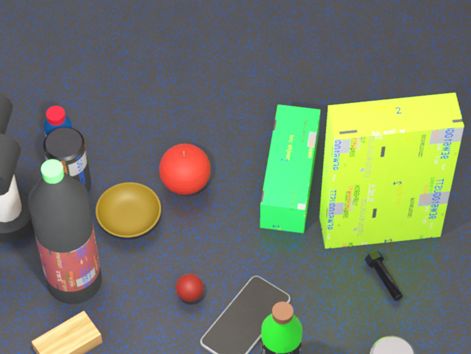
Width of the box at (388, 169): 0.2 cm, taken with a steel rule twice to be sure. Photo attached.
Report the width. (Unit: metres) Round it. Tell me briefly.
Roughly 0.2 m. The 0.2 cm figure must have the wrong number or unit.
